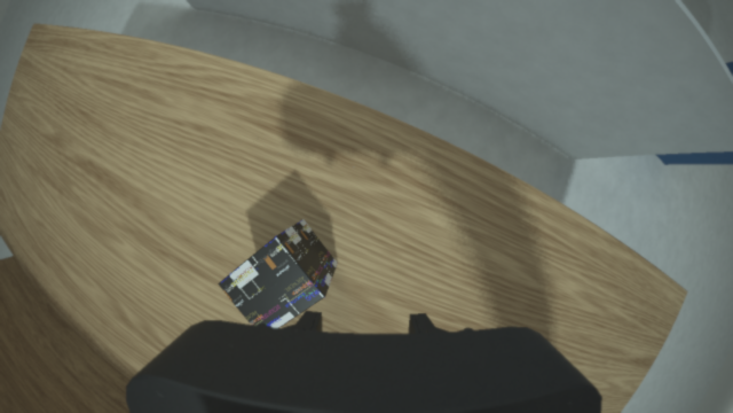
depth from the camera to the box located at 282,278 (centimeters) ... 21.5
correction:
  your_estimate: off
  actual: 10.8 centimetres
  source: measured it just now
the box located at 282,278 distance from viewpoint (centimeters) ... 10.8
